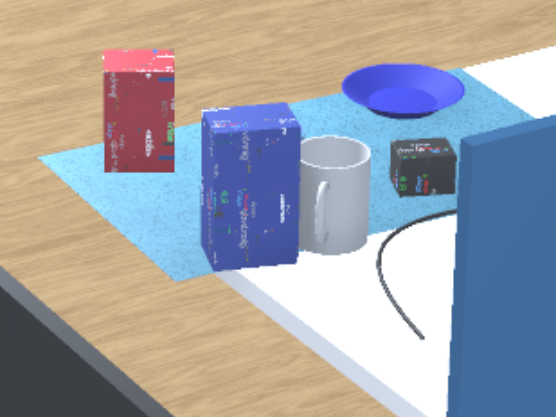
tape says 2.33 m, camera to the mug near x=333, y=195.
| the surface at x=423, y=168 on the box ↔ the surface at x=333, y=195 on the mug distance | 0.14 m. |
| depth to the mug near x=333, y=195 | 2.33 m. |
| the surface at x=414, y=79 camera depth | 2.67 m. |
